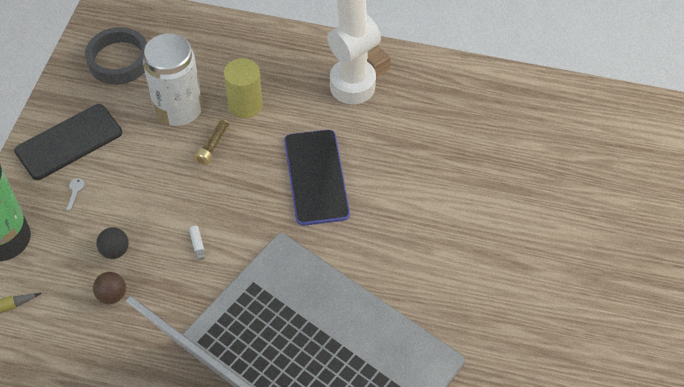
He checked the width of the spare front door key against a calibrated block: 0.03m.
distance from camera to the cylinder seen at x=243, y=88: 1.48m
